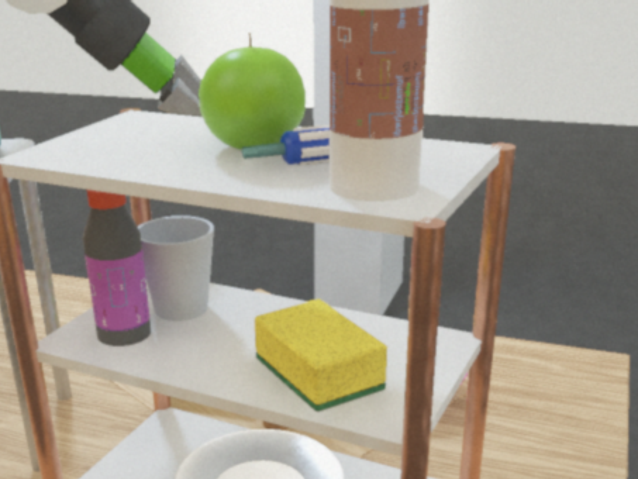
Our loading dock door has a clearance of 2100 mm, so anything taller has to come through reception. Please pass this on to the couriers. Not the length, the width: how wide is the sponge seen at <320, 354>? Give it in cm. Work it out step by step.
Depth ≈ 64.8 cm
Edge pixels: (288, 387), (349, 320)
Size in pixels = √((349 − 288)² + (387 − 320)²) = 91 px
Focal length ≈ 840 px
Actual size = depth × size in pixels / focal length = 64.8 × 91 / 840 = 7.0 cm
